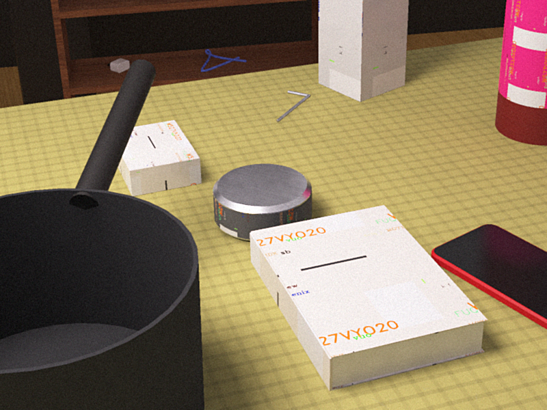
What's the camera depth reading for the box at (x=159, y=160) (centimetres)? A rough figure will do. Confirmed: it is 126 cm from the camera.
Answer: 126 cm
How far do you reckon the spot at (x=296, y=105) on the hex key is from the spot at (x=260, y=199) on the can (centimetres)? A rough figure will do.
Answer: ~36 cm
